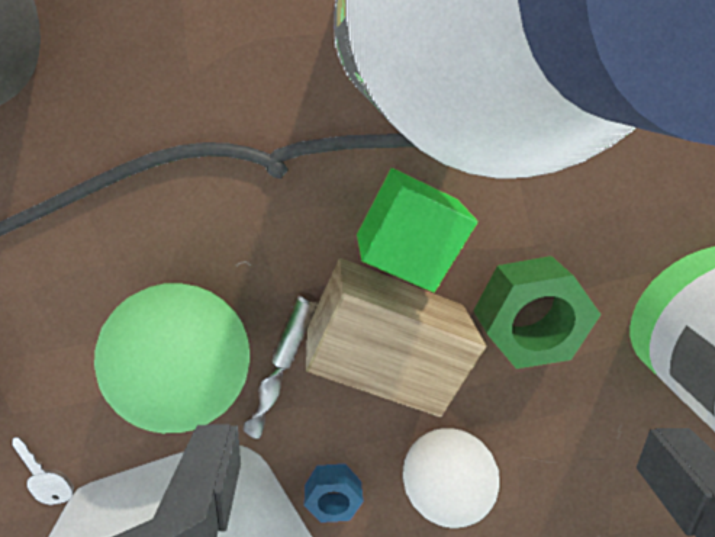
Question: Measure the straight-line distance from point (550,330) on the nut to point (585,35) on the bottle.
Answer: Around 194 millimeters, point to point.

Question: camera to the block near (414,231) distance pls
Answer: 175 millimeters from the camera.

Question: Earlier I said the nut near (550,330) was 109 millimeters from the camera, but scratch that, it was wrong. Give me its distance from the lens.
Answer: The depth is 217 millimeters.

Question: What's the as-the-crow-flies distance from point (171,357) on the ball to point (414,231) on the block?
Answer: 92 millimeters or so.

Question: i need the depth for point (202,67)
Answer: About 178 millimeters.

